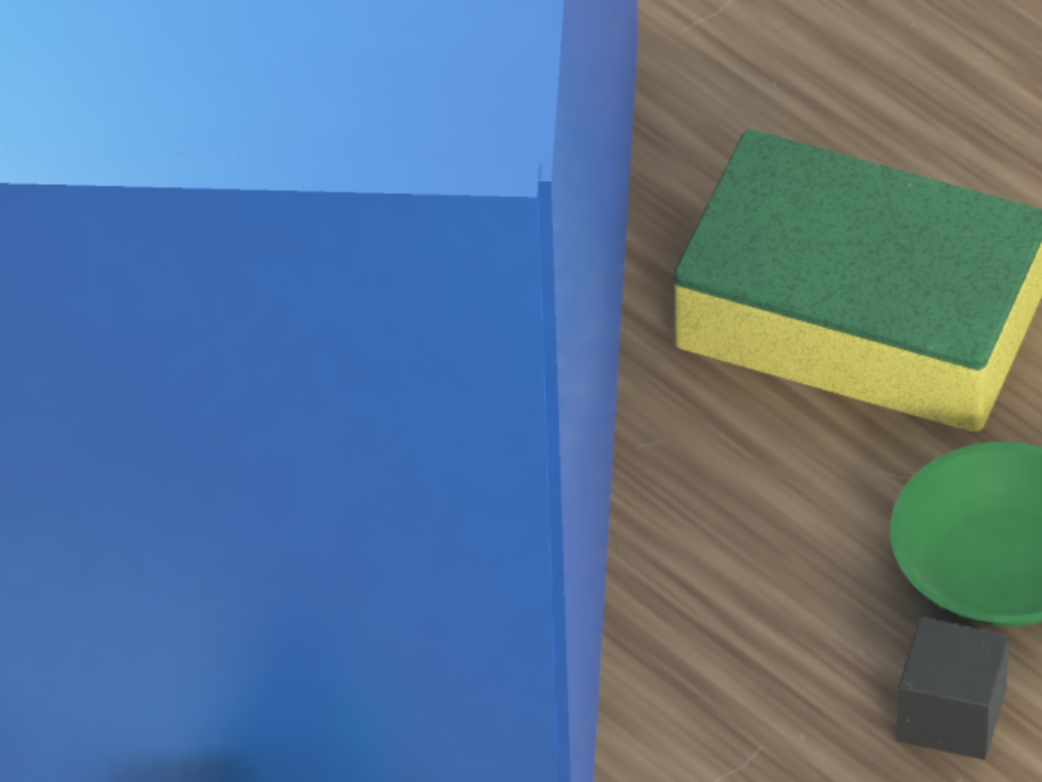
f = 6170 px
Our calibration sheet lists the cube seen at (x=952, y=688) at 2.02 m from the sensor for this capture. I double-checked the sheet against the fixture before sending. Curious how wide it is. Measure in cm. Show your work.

Depth ~ 202.0 cm, as given
Opposite edges: (903, 678), (1003, 699)
Size in the image = sqrt((1003 - 903)**2 + (699 - 678)**2) = 102 px
True size = depth * size in the image / focal length = 202.0 * 102 / 6170 = 3.3 cm
